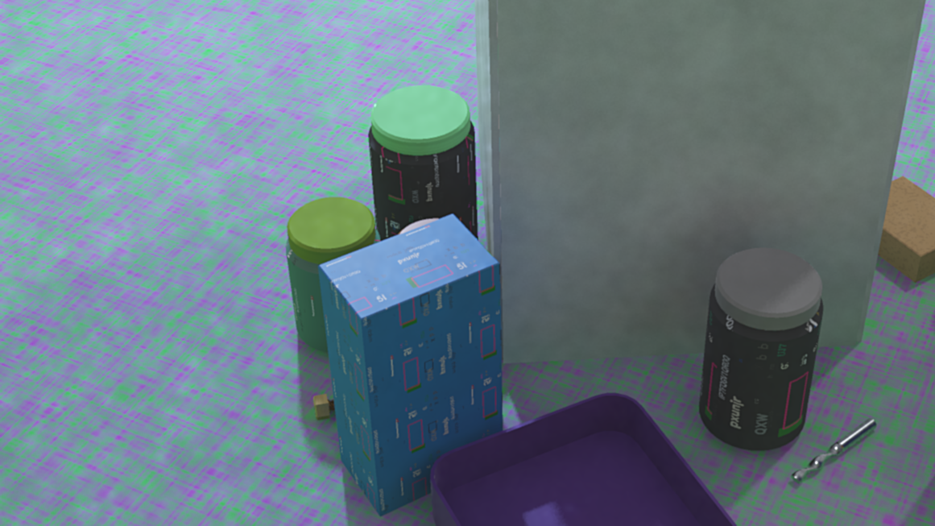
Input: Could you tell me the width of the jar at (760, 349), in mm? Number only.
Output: 71
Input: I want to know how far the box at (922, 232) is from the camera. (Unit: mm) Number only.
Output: 1155
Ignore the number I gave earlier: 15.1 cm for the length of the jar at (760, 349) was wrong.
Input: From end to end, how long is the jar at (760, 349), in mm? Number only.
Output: 140
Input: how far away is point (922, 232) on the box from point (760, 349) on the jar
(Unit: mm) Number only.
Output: 270
